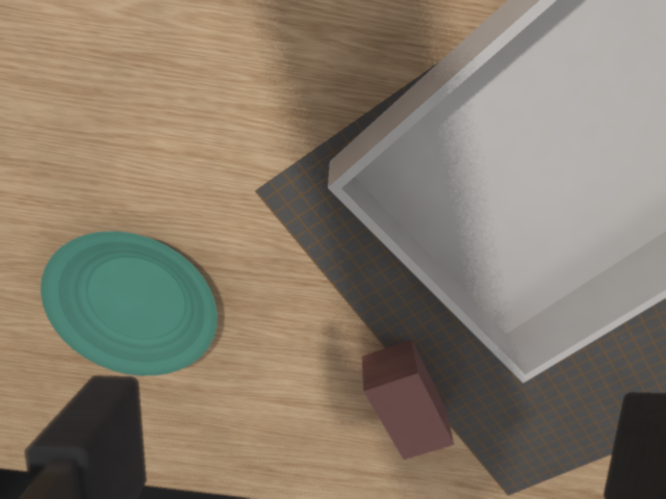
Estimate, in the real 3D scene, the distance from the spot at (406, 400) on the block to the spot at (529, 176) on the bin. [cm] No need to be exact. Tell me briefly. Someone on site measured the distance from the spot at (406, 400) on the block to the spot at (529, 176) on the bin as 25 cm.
Straight line: 25 cm.
